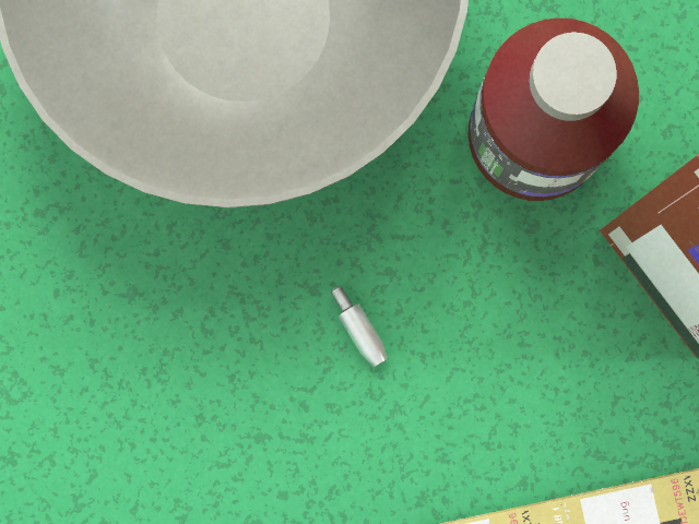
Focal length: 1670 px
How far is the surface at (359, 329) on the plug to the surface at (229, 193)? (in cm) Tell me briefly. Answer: Roughly 8.4 cm in a straight line.
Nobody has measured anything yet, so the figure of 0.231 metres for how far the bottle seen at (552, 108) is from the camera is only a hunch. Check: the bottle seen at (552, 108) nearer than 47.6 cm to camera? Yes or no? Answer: No.
